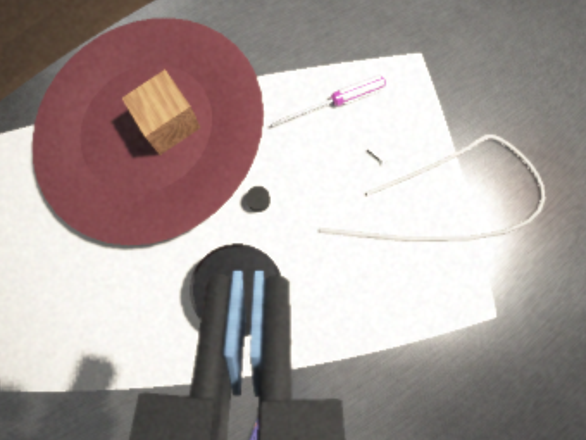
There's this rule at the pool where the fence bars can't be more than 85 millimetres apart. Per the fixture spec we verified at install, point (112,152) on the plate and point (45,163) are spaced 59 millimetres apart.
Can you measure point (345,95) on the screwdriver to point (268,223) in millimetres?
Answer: ~114 millimetres
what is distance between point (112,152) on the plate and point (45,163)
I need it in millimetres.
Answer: 59 millimetres
